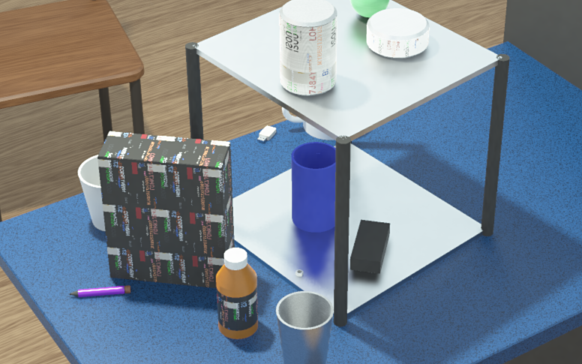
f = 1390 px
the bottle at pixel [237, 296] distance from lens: 6 feet
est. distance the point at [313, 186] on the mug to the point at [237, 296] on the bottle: 0.8 feet
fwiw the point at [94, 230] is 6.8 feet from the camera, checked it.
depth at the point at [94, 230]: 6.8 feet
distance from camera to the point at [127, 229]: 6.3 feet
